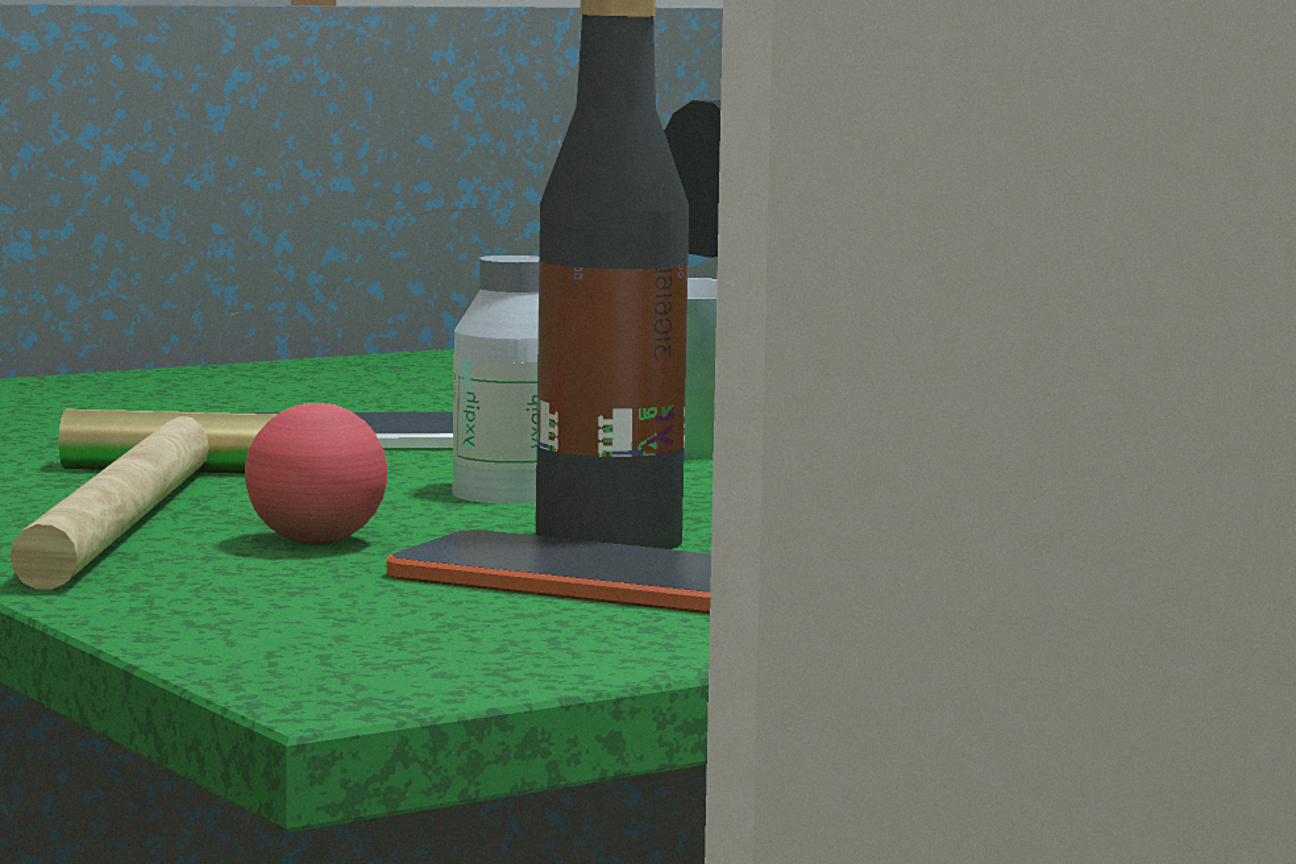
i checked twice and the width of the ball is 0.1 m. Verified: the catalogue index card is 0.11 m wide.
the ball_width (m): 0.1
